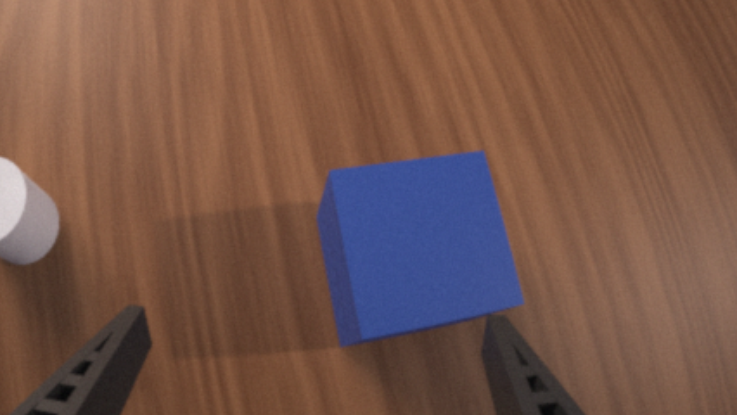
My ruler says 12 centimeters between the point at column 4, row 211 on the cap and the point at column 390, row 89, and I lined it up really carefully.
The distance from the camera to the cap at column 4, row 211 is 11.6 centimeters.
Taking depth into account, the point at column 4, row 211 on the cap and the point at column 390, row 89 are 12 centimeters apart.
